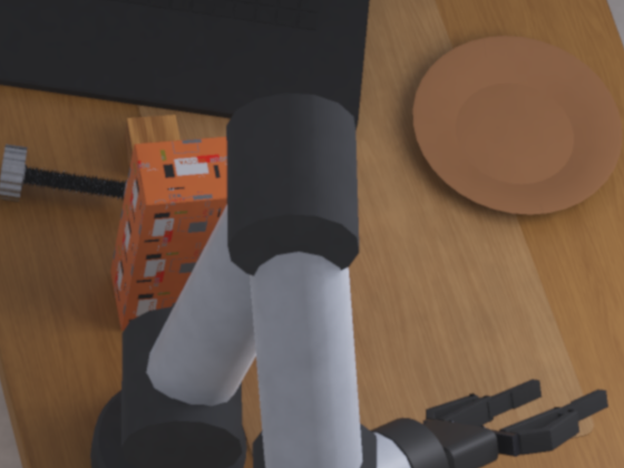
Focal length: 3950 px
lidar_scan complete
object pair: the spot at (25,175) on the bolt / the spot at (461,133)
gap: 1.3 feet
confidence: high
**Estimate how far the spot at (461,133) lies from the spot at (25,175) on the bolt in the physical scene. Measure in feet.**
1.3

